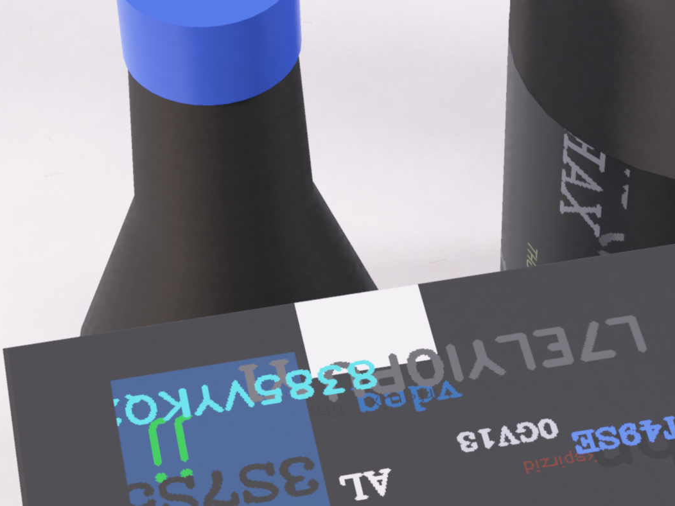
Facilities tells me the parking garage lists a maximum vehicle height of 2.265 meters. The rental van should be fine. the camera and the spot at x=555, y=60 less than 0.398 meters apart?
No
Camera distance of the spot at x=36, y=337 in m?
0.659
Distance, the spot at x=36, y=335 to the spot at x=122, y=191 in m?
0.056
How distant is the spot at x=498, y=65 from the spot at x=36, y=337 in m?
0.162
